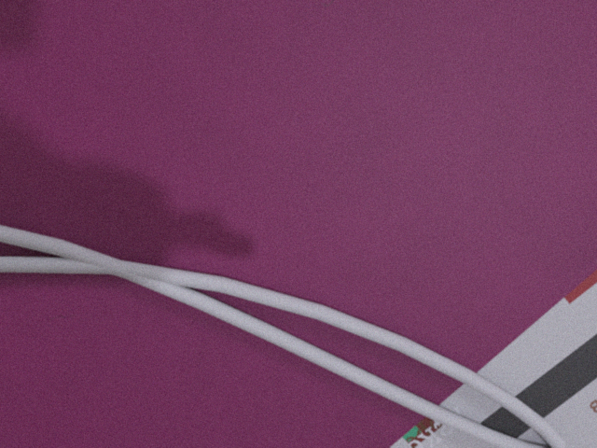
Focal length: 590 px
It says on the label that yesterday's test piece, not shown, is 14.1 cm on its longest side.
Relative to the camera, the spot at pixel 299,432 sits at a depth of 24.7 cm.
